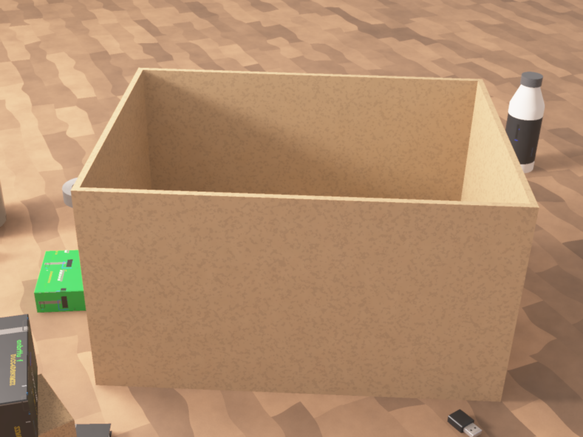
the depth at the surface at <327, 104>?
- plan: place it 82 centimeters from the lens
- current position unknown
Around 98.2 centimeters.
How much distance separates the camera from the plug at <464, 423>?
Around 77.9 centimeters.
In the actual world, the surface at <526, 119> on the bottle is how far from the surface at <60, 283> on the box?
Around 68.9 centimeters.
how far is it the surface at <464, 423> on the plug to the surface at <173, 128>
Around 48.3 centimeters.
